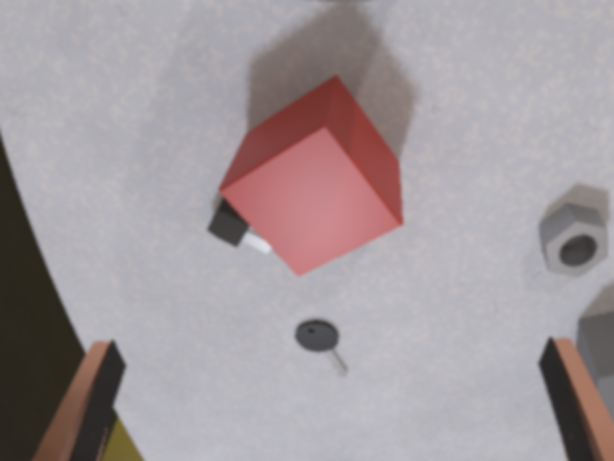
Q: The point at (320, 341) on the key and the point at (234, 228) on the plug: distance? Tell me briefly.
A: The distance is about 10 cm.
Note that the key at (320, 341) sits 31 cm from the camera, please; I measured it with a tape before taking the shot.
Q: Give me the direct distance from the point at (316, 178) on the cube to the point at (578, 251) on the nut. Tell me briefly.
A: I get 15 cm.
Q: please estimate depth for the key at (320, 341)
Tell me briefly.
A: The camera is 31 cm from the key at (320, 341).
